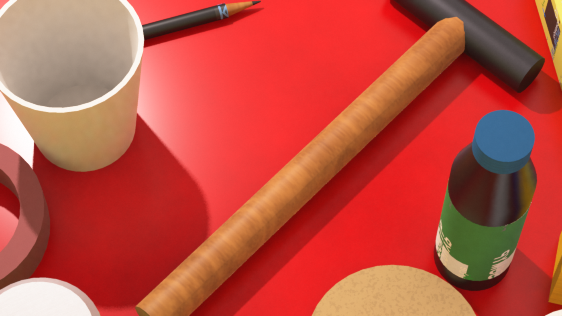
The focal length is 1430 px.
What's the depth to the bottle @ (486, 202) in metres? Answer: 0.74 m
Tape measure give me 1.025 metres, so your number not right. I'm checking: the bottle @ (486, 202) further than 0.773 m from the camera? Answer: yes
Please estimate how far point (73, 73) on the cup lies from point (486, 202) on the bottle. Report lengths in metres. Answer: 0.398 m
